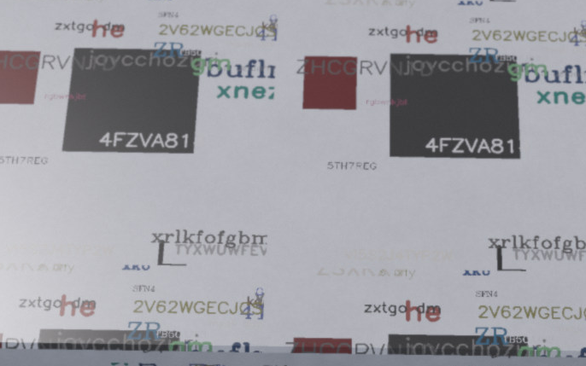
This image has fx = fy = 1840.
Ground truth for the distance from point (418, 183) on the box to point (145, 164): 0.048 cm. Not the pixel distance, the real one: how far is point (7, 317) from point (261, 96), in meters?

Around 0.061 meters, point to point.

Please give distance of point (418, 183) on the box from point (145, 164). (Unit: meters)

About 0.048 meters, going by the photo. Is 0.048 cm a typo?

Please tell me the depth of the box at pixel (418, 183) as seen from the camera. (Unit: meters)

It's about 0.324 meters away.

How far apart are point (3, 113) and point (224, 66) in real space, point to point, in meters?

That's roughly 0.041 meters.

